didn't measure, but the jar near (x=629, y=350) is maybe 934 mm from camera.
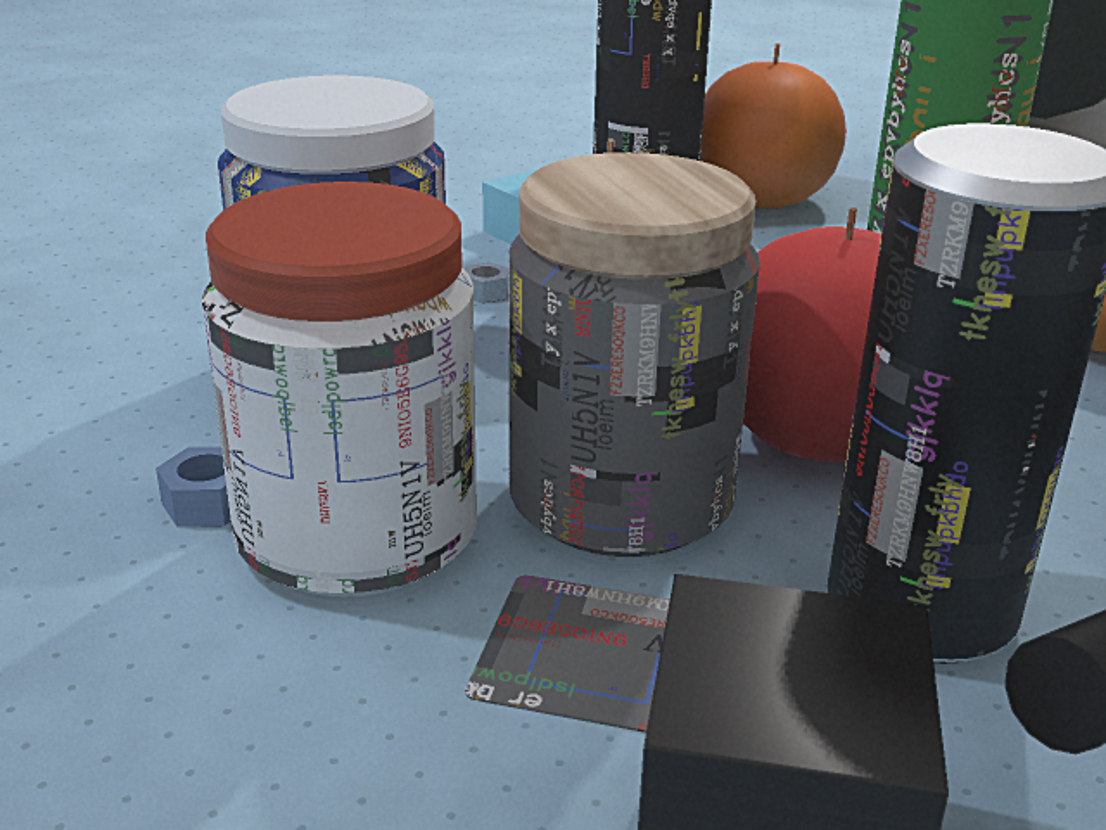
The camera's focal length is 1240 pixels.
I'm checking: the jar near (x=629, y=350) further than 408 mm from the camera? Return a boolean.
false
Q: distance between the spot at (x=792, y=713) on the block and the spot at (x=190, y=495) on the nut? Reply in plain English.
Measured point to point, the spot at (x=792, y=713) on the block and the spot at (x=190, y=495) on the nut are 213 mm apart.
